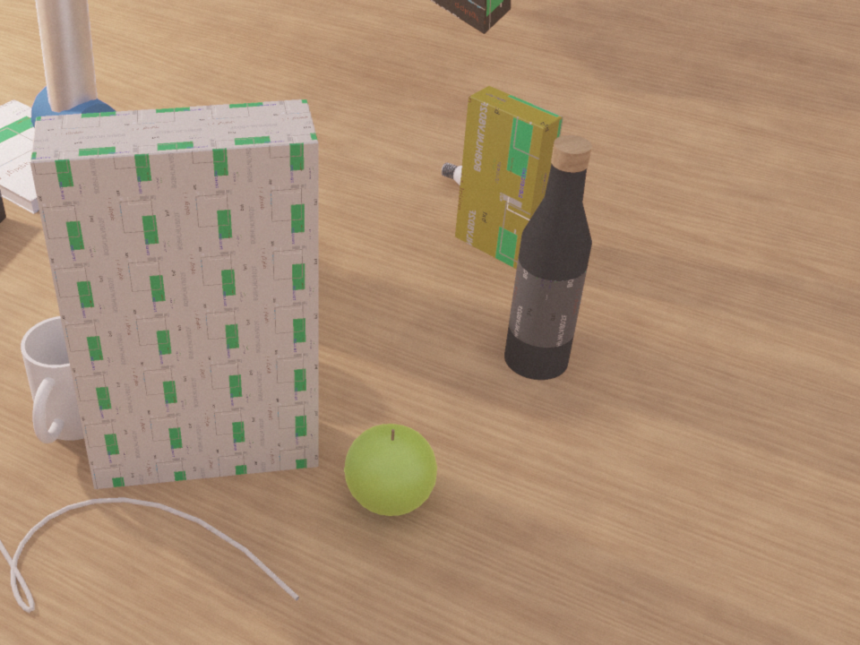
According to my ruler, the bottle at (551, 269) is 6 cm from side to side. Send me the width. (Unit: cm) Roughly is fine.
6 cm

